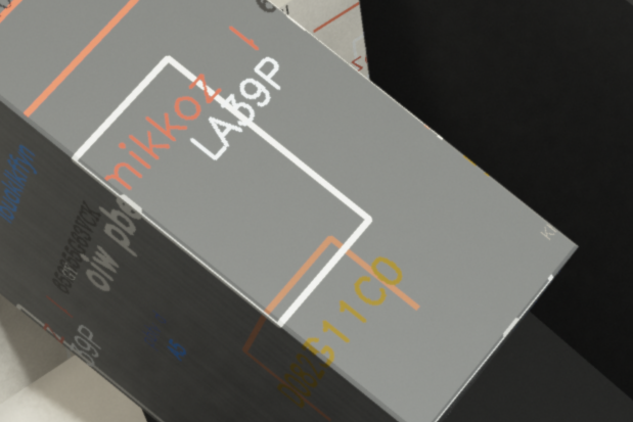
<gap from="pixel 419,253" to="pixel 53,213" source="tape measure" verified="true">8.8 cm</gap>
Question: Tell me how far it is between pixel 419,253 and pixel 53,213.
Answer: The direct distance between pixel 419,253 and pixel 53,213 works out to 8.8 cm.

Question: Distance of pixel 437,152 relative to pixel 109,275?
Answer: Taking depth into account, pixel 109,275 and pixel 437,152 are 8.3 cm apart.

